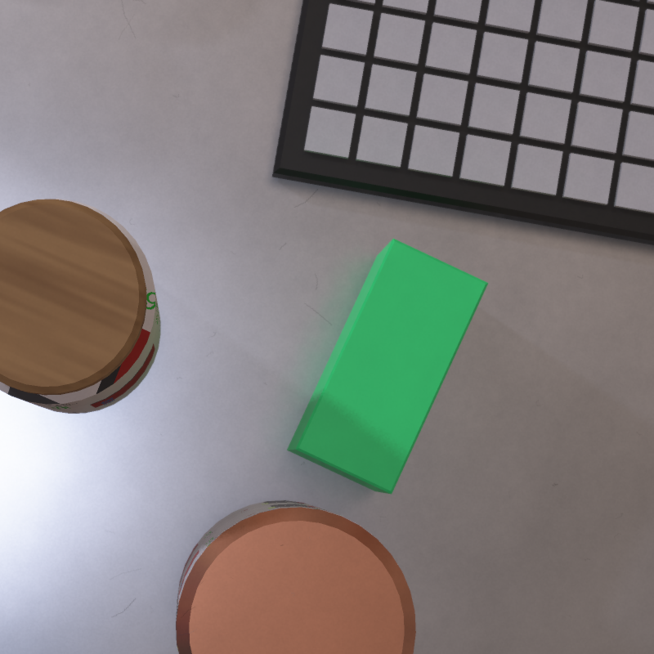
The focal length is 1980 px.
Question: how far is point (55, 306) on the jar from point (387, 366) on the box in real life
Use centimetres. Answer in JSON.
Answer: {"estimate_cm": 14}

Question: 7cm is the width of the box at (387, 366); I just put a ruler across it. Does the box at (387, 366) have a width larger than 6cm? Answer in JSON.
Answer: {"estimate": true}

